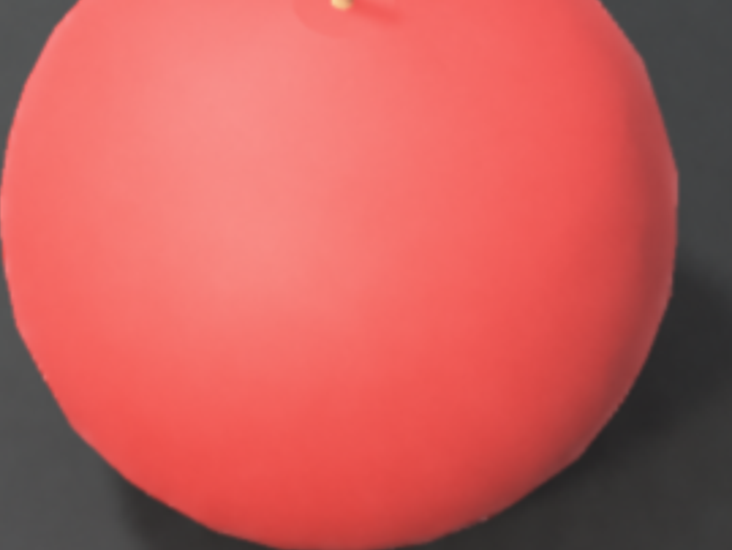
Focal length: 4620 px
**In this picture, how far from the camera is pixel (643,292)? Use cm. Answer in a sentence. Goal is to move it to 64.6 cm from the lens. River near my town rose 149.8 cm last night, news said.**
The range from the camera to pixel (643,292) is 52.8 cm.

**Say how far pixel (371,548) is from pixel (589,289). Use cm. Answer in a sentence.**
The distance from pixel (371,548) to pixel (589,289) is 4.4 cm.

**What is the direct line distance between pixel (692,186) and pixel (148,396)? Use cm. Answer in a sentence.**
The Euclidean distance from pixel (692,186) to pixel (148,396) measures 10.7 cm.

